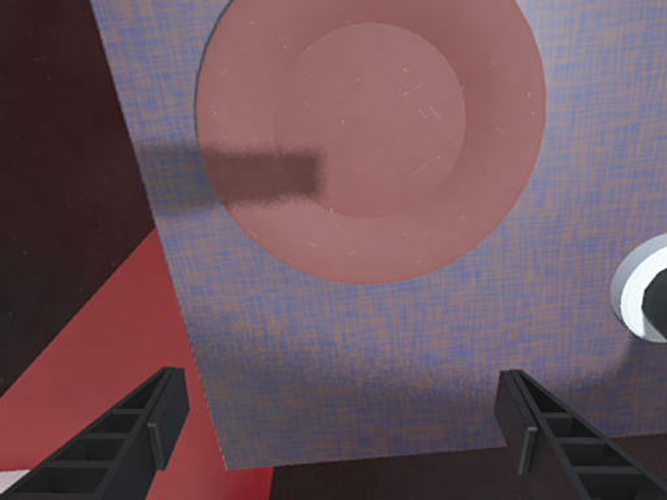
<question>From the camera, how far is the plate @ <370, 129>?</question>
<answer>About 34.6 centimetres.</answer>
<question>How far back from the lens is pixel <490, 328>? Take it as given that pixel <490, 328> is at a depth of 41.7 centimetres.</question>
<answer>41.7 centimetres.</answer>
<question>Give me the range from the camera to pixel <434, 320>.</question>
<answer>About 41.4 centimetres.</answer>
